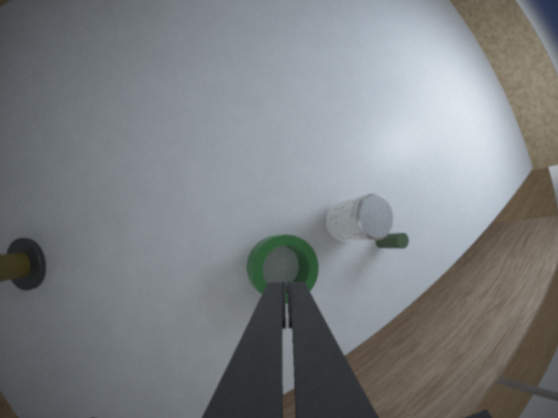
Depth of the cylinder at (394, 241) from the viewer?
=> 46.4 cm.
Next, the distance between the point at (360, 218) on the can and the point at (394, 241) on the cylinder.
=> 12.7 cm.
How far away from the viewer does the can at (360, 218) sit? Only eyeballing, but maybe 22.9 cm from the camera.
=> 38.8 cm.
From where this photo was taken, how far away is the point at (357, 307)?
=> 49.2 cm.
